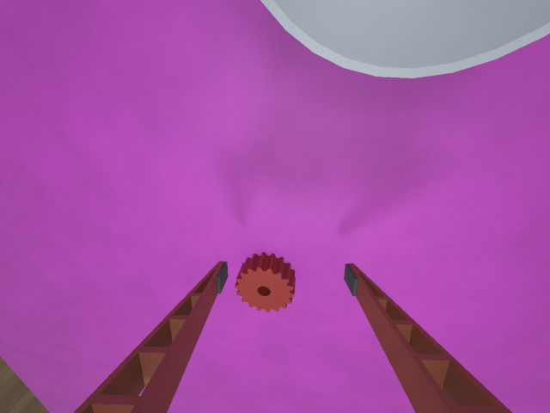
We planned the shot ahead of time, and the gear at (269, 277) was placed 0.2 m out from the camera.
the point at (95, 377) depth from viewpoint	0.421 m
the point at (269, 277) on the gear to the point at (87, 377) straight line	0.533 m
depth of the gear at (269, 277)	0.2 m
